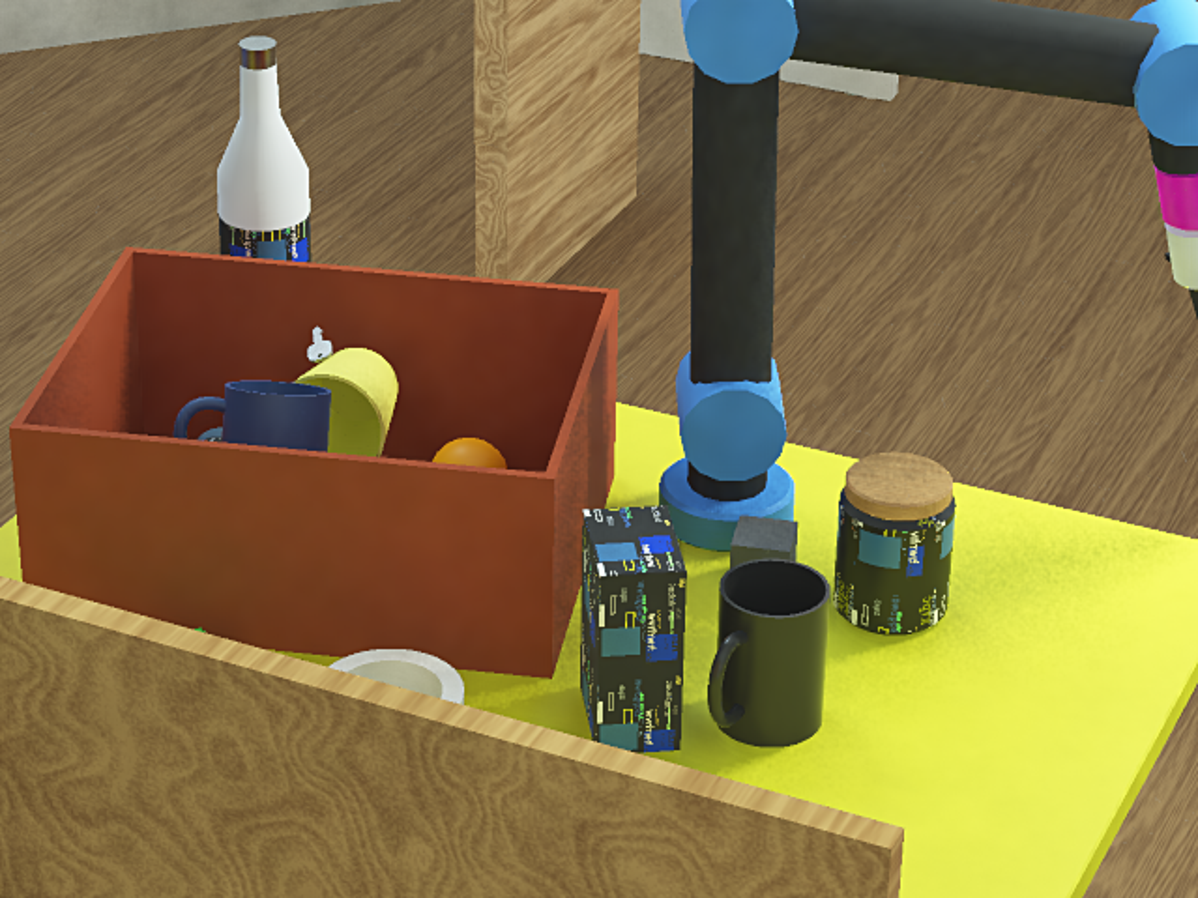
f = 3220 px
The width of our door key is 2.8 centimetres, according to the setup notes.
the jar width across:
8 centimetres
